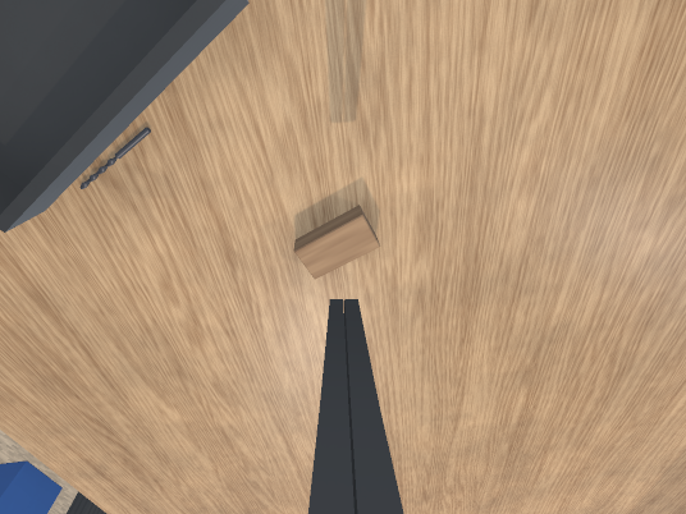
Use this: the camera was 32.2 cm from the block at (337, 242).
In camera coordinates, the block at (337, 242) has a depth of 32.2 cm.
